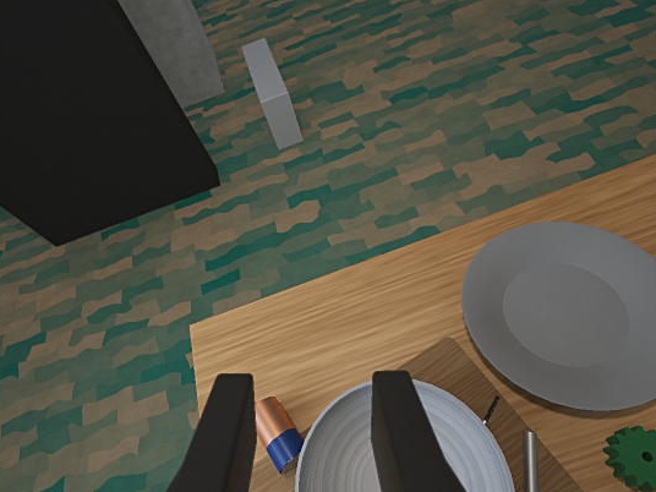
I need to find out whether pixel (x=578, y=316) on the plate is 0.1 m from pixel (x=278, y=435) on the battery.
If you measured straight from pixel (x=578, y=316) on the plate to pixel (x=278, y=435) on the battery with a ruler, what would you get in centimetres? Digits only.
30.9
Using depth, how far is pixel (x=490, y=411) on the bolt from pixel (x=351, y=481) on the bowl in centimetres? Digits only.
13.9
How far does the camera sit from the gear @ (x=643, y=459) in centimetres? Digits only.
31.9
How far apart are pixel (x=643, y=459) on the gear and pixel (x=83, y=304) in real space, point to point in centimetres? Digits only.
182.2
